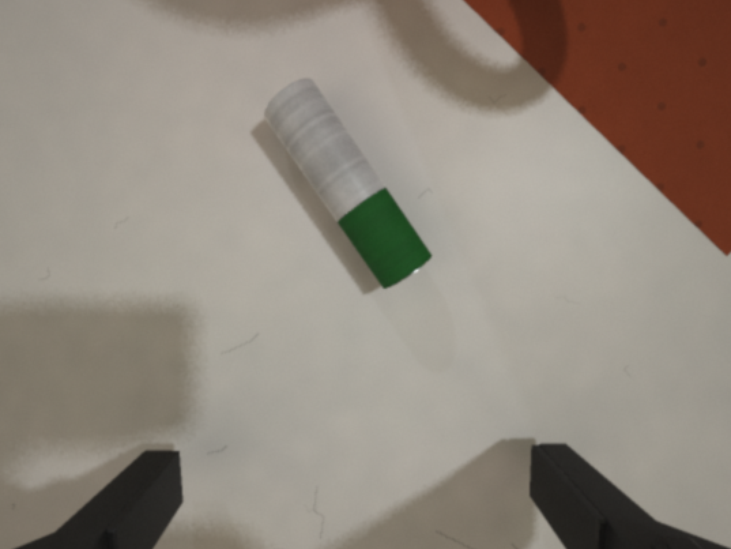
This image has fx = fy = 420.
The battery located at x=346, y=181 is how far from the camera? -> Roughly 9.4 cm
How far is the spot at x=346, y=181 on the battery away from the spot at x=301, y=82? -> Roughly 2.4 cm
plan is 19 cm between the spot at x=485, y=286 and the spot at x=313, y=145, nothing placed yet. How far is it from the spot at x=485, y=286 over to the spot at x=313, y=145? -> Roughly 5.6 cm
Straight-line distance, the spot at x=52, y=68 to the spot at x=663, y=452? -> Roughly 18.9 cm
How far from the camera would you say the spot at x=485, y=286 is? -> Roughly 11 cm
